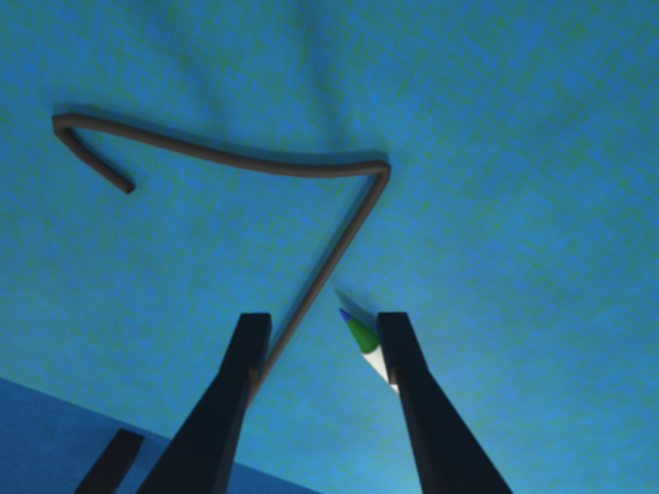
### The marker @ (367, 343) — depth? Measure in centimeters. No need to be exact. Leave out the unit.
17

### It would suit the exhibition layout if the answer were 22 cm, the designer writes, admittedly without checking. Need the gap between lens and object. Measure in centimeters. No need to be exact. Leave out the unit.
17

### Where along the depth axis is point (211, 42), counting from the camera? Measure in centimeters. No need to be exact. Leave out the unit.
12

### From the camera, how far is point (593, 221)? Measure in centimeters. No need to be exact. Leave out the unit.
14

